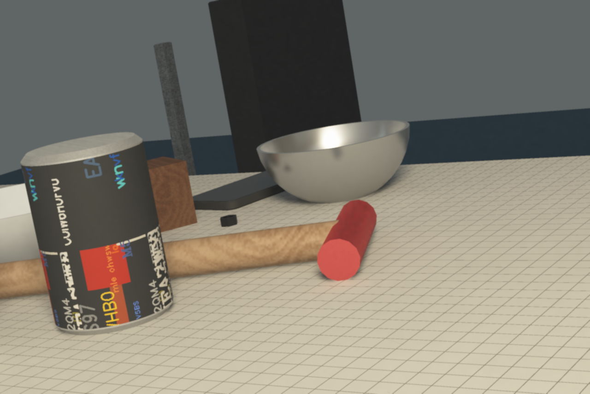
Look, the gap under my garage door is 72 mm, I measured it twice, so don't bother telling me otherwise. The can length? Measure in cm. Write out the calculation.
Distance from the camera ≈ 69.3 cm
Opposite edges: (79, 138), (117, 330)
Span in the image = √((117 − 79)² + (330 − 138)²) = 196 px
Focal length ≈ 1150 px
Real span = distance from the camera × span in the image ÷ focal length = 69.3 × 196 ÷ 1150 = 11.8 cm
